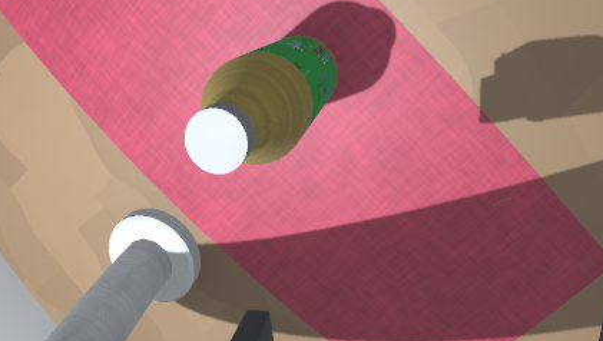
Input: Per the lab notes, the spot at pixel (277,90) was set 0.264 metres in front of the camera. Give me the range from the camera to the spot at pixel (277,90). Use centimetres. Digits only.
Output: 26.4
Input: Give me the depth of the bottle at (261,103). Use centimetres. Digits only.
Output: 25.4
